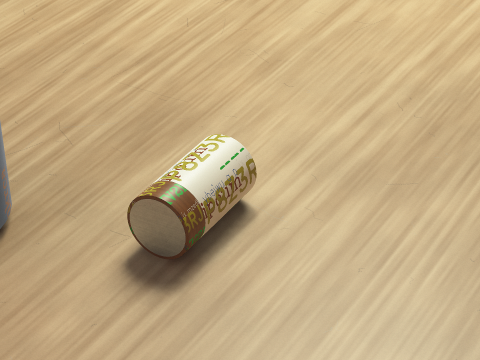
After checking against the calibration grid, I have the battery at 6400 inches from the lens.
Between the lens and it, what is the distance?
That 6400 inches doesn't fit this picture. I'd estimate 21.6 inches.
